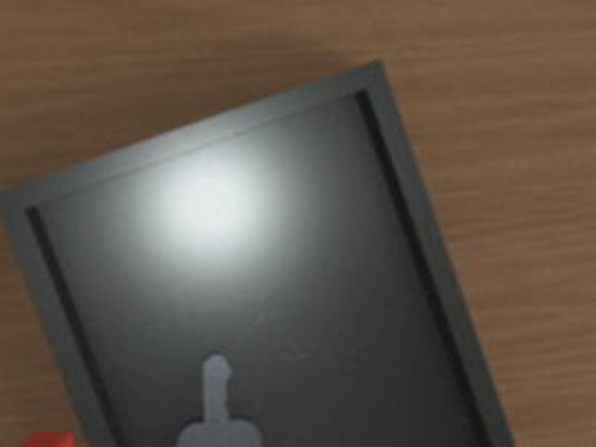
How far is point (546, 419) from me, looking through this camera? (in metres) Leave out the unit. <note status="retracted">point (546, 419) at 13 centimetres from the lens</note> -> 0.299
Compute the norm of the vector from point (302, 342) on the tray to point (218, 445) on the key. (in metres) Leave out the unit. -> 0.041
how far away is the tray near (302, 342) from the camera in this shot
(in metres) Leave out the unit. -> 0.283
